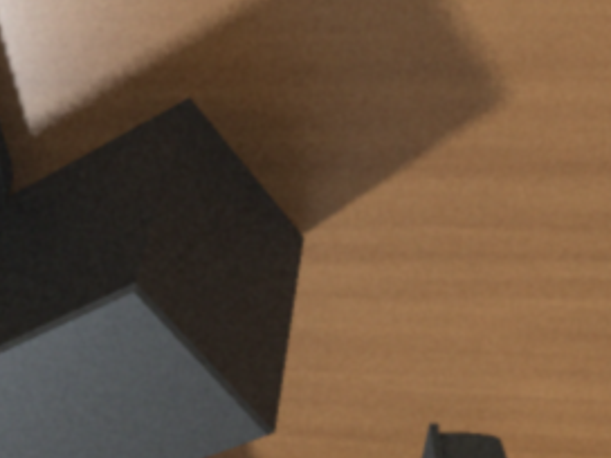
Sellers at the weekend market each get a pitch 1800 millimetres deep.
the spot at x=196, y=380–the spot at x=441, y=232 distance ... 60 millimetres
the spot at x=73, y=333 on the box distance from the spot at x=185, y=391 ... 19 millimetres
